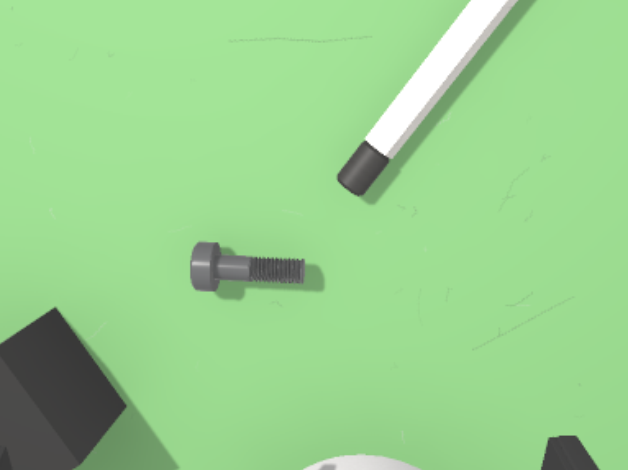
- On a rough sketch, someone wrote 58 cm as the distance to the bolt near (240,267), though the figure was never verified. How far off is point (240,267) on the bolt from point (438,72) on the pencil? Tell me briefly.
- Around 7.8 cm, point to point.
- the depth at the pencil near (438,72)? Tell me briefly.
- Maybe 18.2 cm.
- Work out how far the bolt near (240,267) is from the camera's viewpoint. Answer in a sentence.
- The bolt near (240,267) sits about 19.7 cm away.
